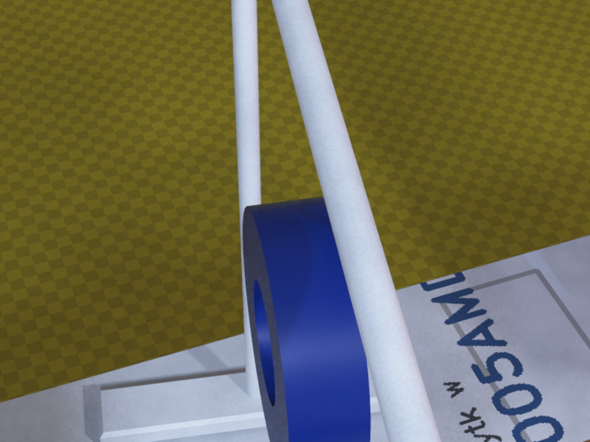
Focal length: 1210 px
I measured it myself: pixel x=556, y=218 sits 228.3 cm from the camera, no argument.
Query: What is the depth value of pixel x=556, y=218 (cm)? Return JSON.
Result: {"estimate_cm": 228.3}
